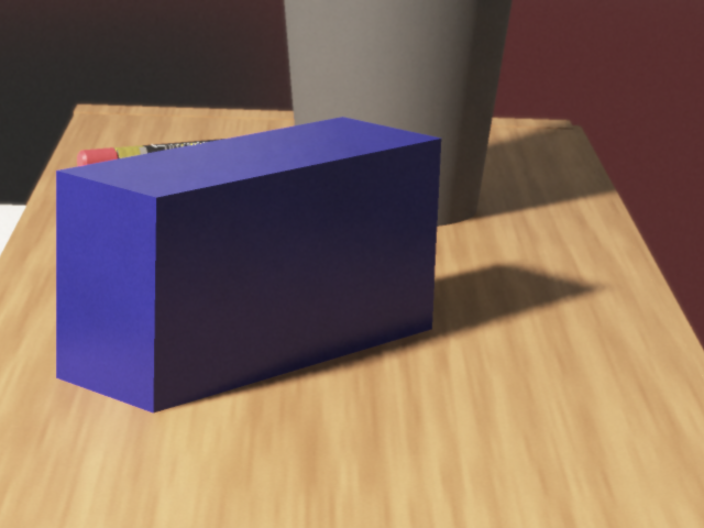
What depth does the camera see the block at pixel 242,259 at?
536 mm
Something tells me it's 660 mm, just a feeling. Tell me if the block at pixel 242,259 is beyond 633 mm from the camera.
no
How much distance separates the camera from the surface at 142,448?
501 mm
